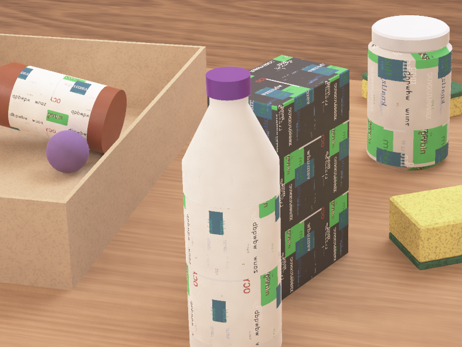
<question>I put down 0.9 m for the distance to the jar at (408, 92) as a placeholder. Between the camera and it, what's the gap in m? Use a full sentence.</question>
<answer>The camera sees the jar at (408, 92) at a depth of 1.19 m.</answer>
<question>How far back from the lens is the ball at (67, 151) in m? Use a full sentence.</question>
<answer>The camera is separated from the ball at (67, 151) by 1.21 m.</answer>
